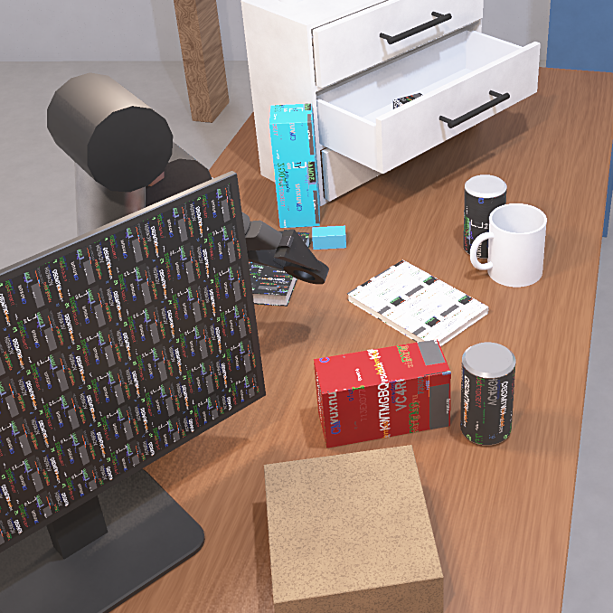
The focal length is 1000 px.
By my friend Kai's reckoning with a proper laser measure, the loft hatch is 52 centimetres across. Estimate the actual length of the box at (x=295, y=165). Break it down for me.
Depth ≈ 163.8 cm
Edge pixels: (289, 105), (299, 226)
Size in pixels = √((299 − 289)² + (226 − 105)²) = 121 px
Real size = depth × size in pixels / focal length = 163.8 × 121 / 1000 = 19.8 cm
